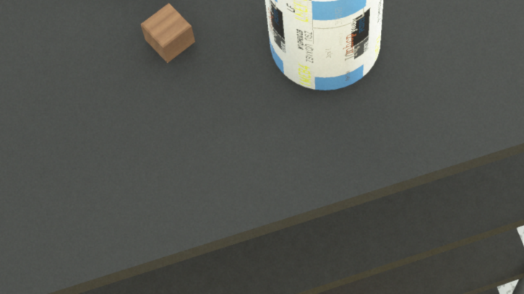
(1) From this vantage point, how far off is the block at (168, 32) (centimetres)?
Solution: Its depth is about 67.3cm.
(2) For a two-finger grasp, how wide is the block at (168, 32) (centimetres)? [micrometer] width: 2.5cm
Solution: 2.5cm
